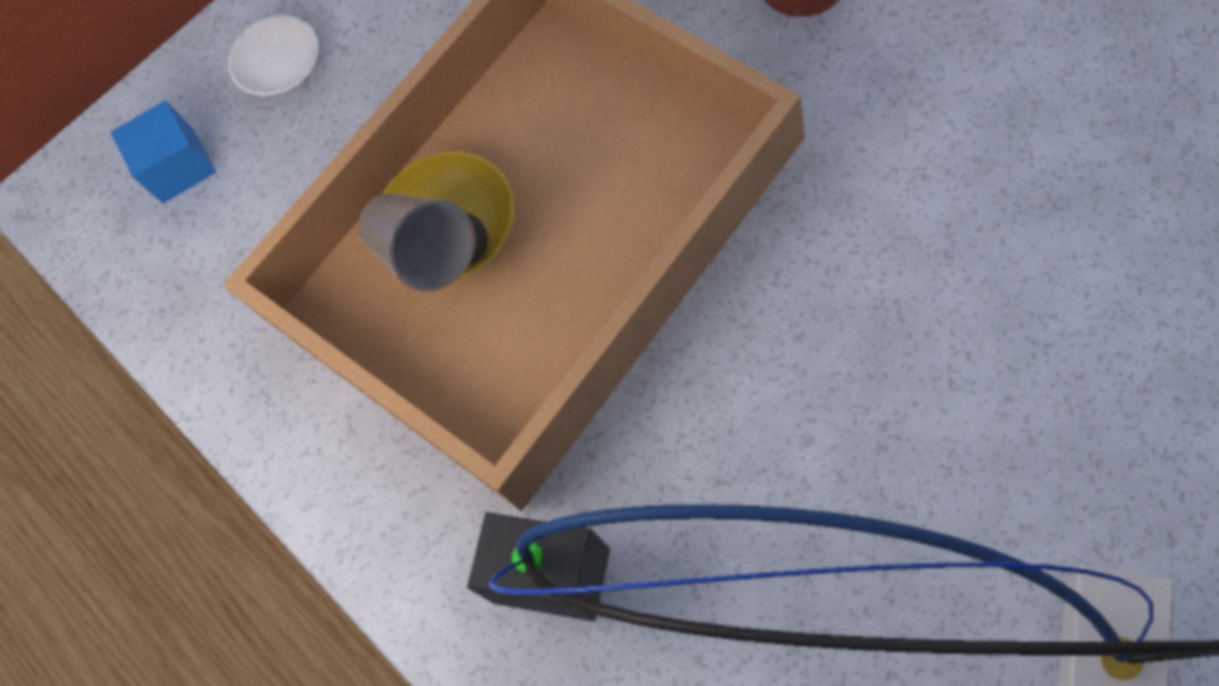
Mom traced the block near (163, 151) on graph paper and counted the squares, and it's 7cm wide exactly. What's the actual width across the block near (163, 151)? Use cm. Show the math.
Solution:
True span = 7.0 cm, as given
Answer: 7.0 cm
